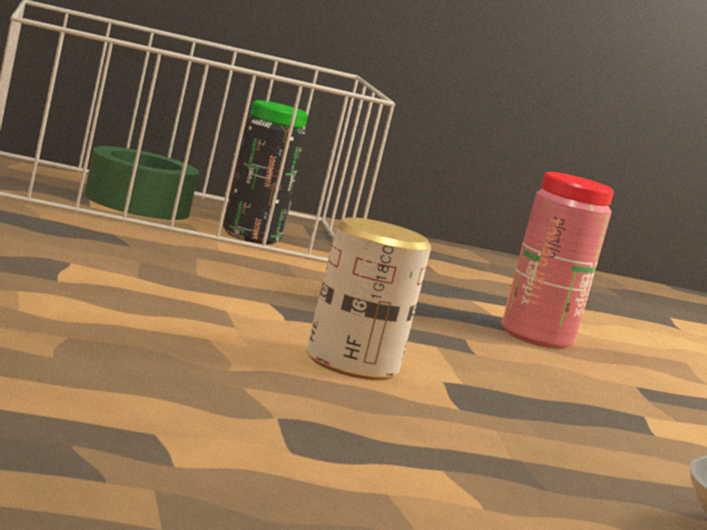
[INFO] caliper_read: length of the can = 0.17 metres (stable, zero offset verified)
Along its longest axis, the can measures 0.17 metres.
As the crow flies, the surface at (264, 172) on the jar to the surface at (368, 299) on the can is 0.594 metres.
